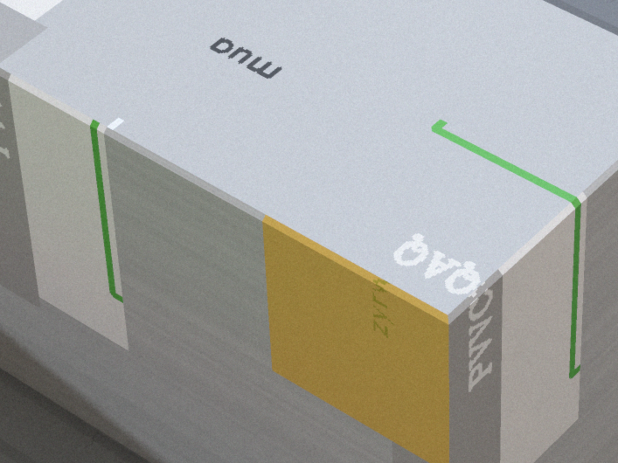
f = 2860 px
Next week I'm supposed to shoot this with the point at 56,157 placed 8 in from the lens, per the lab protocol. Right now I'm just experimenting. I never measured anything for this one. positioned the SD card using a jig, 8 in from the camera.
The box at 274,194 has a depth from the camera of 16.5 in.
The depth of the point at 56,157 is 17.5 in.
